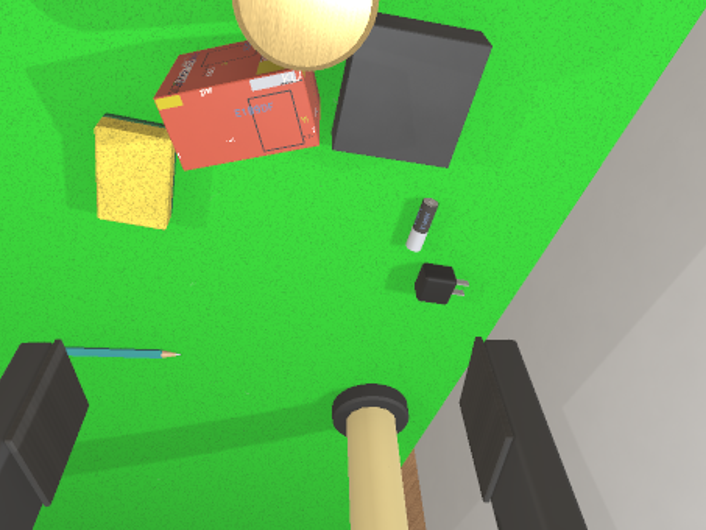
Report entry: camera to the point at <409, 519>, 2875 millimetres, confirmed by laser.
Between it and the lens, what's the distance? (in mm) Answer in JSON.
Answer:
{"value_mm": 2875}
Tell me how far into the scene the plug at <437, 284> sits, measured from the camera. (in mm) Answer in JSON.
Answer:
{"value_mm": 543}
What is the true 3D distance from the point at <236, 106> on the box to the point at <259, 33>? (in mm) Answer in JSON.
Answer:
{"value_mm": 71}
